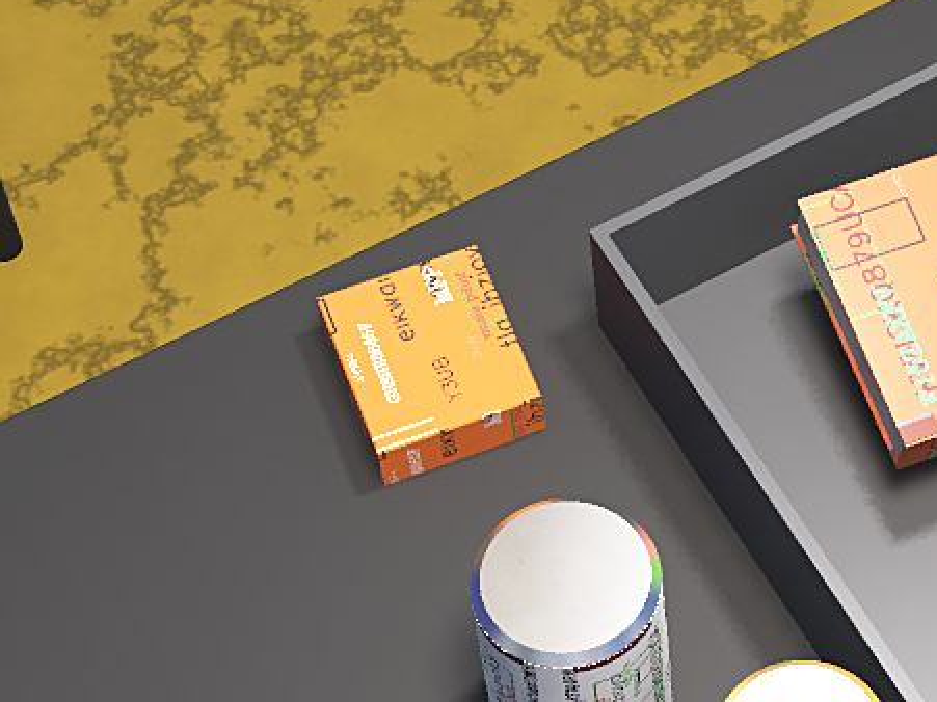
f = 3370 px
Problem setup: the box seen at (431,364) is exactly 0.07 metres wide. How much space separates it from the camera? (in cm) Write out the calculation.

True size = 7.0 cm (your figure)
Endpoints: (350, 392), (512, 334)
Size in the image = √((512 - 350)² + (392 - 334)²) = 172 px
Depth = focal length × true size / size in the image = 3370 × 7.0 / 172 = 137.2 cm
